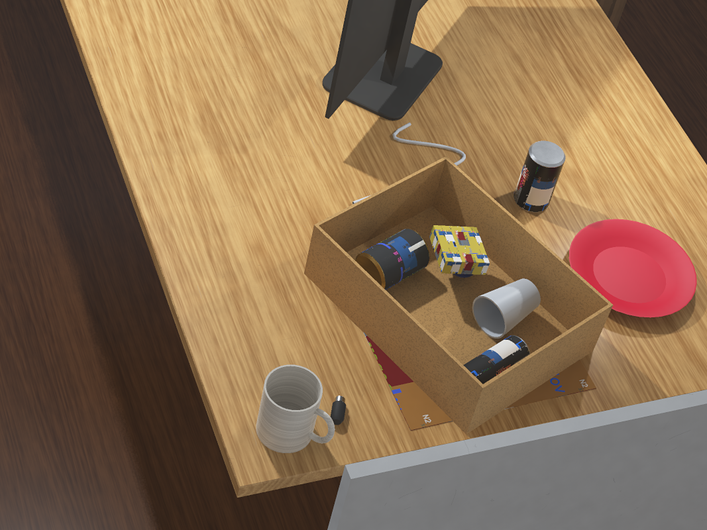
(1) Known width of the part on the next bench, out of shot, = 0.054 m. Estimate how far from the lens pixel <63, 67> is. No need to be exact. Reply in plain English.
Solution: The camera is 4.2 m from pixel <63, 67>.
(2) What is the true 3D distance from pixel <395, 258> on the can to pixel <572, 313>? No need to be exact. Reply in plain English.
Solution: About 0.3 m.
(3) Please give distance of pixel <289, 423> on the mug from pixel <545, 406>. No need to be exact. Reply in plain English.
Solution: Approximately 0.4 m.
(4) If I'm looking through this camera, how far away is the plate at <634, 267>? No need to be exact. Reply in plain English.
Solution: It's about 2.8 m away.
